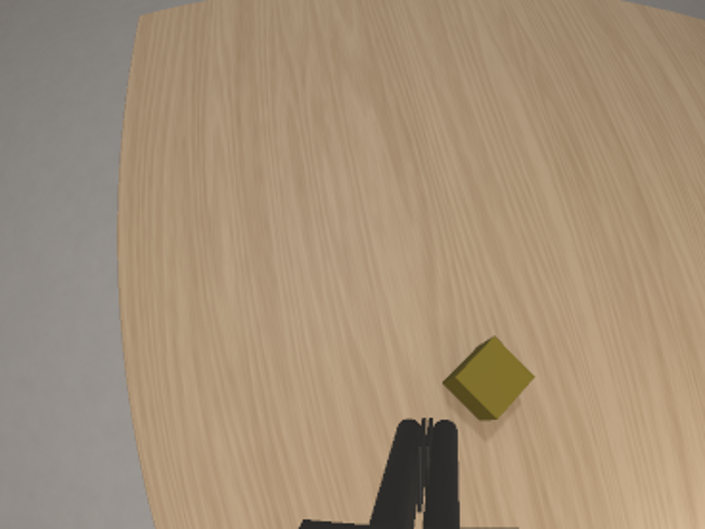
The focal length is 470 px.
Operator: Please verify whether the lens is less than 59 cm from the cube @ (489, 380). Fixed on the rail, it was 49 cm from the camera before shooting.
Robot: Yep.
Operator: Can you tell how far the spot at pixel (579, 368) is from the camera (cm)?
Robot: 56
